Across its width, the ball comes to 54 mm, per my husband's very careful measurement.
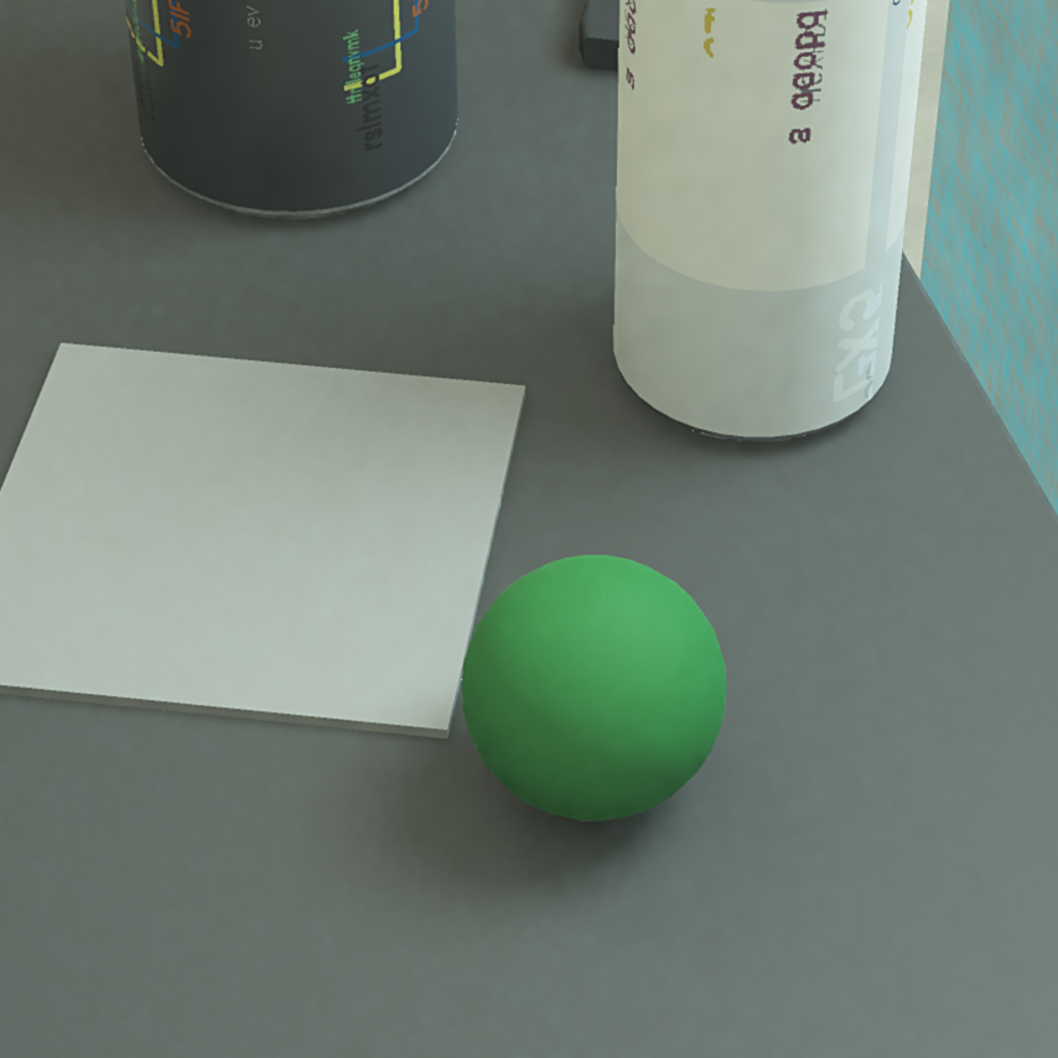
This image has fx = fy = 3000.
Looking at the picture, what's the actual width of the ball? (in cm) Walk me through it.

Actual size = 5.4 cm, as given
So the width is 5.4 cm.
